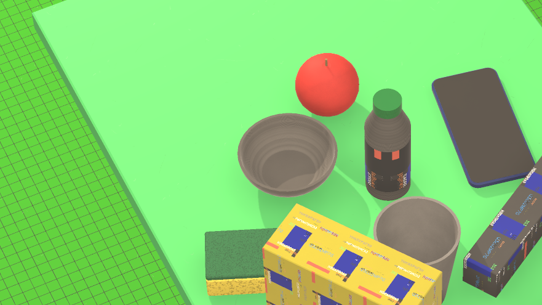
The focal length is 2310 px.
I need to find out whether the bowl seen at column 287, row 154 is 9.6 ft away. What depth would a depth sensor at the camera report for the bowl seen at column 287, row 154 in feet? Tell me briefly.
Maybe 8.2 ft.

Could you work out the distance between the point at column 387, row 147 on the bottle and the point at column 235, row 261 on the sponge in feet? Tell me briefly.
approx 0.6 ft

